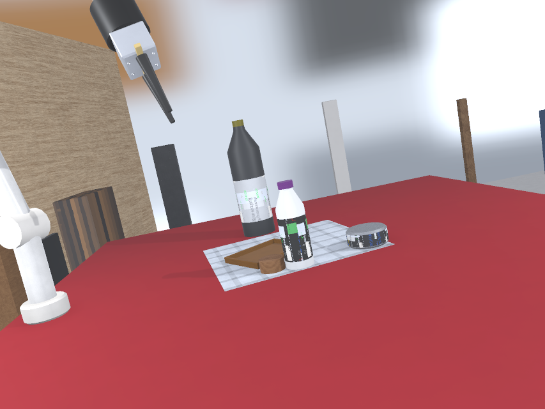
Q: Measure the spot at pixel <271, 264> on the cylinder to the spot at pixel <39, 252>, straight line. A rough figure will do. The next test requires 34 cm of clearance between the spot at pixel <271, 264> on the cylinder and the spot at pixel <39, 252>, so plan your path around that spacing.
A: 43 cm
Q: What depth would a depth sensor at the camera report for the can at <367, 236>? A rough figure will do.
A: 89 cm
